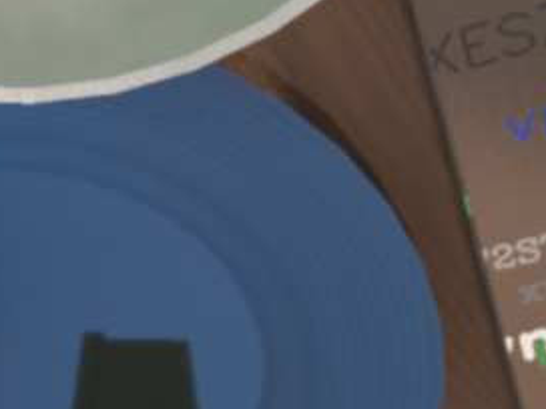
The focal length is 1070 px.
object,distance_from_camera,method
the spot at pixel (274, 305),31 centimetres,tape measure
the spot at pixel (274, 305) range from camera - 31 centimetres
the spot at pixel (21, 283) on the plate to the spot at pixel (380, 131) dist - 11 centimetres
